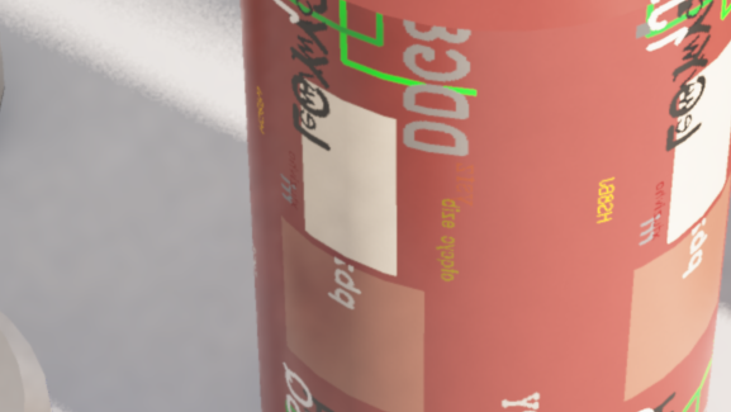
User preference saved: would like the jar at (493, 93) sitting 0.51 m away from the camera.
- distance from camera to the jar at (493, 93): 0.37 m.
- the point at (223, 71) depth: 0.55 m.
